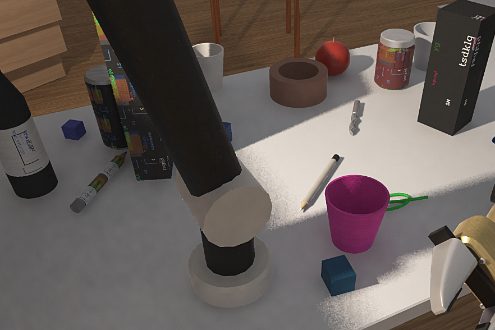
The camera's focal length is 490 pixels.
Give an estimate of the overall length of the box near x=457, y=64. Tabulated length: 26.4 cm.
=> 26.4 cm
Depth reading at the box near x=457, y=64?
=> about 99.2 cm
